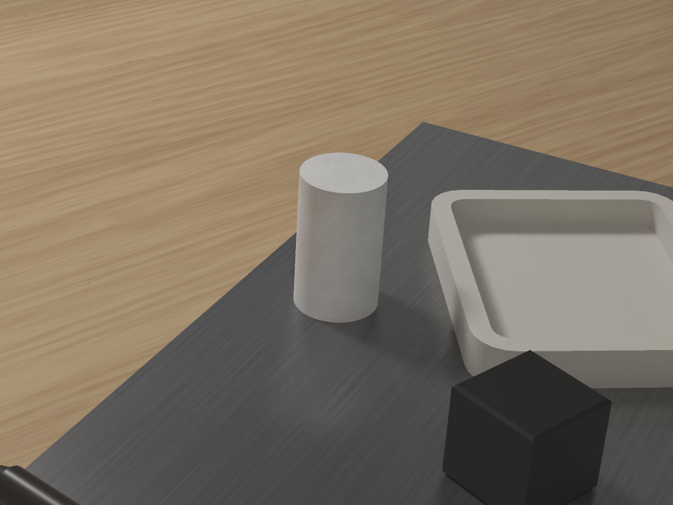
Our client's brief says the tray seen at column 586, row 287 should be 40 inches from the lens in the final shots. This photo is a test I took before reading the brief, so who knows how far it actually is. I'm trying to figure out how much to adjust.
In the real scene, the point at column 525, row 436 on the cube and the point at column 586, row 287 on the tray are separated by 5.4 inches, point to point.
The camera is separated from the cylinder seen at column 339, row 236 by 19.5 inches.
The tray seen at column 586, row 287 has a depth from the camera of 21.1 inches.
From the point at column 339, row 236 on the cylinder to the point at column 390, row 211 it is 3.6 inches.
